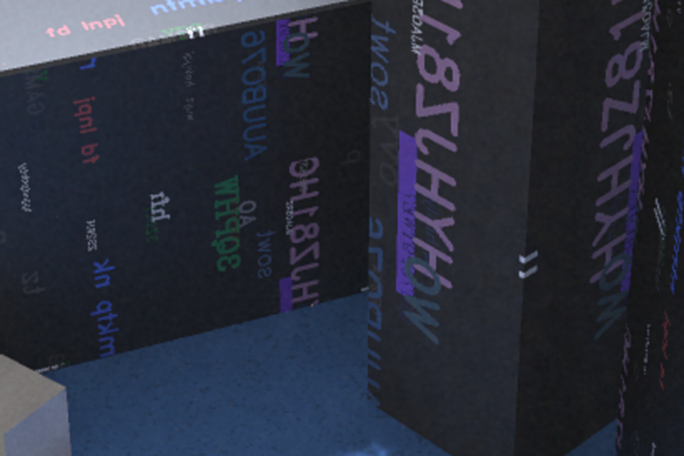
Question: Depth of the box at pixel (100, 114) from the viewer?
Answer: Maybe 447 millimetres.

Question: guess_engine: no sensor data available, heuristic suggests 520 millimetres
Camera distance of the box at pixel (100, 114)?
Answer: Depth: 447 millimetres.

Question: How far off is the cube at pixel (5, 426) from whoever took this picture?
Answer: It's roughly 437 millimetres from the lens.

